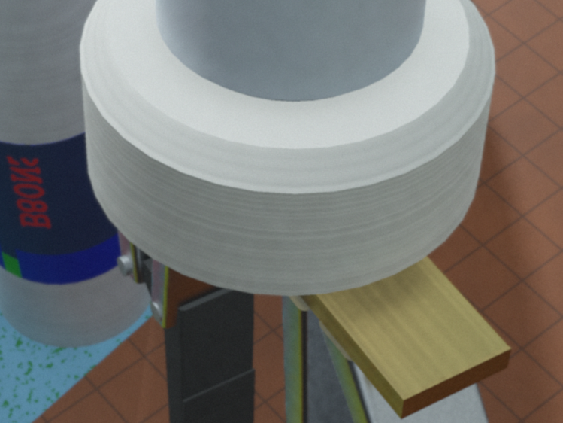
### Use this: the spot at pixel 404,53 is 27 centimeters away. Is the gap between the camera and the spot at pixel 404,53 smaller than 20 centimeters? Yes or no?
no

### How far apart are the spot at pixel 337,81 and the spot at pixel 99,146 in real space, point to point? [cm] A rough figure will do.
4 centimeters

